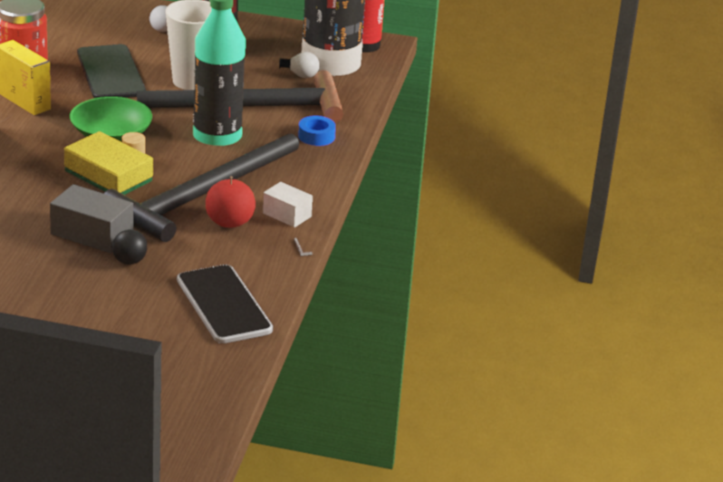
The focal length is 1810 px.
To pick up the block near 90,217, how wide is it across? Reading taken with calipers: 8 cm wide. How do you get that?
Real size = 8.0 cm (from the question)
So the width is 8.0 cm.
